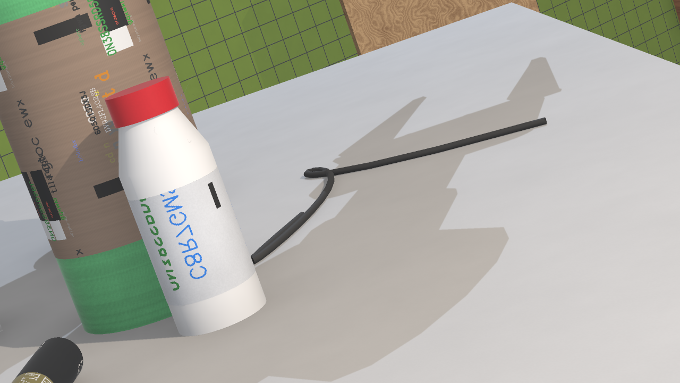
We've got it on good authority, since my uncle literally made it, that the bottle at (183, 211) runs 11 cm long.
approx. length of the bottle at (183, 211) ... 11 cm
